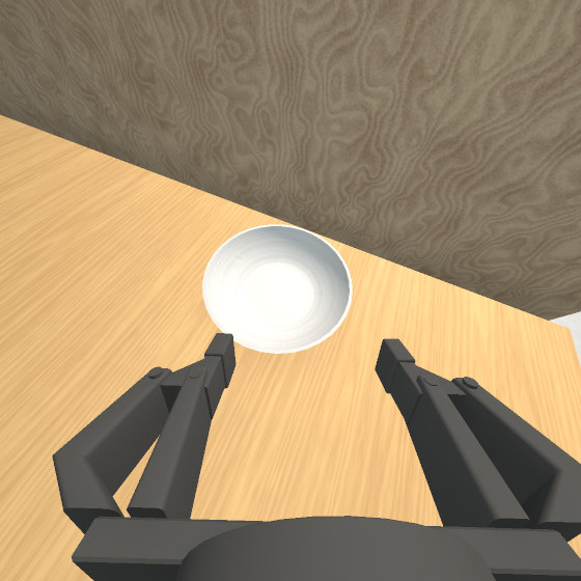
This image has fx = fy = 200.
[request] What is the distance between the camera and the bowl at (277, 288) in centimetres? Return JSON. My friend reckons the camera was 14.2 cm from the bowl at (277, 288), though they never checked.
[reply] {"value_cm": 22.7}
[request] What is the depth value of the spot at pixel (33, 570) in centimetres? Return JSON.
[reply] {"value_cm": 12.3}
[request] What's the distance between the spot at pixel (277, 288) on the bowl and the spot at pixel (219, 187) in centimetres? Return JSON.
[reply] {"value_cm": 21.3}
